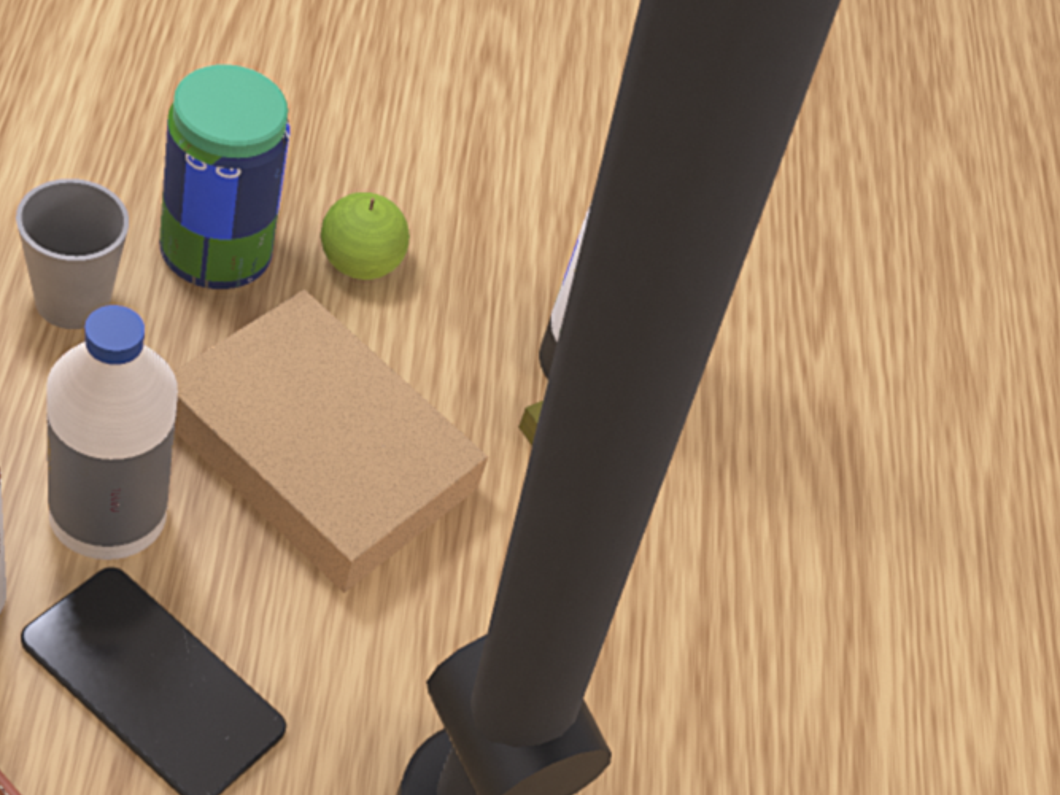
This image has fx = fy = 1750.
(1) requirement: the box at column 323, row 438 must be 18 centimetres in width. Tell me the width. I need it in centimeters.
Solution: 13 centimetres
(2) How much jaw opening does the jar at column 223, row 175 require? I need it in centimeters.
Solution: 7 centimetres
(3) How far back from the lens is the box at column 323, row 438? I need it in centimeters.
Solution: 110 centimetres
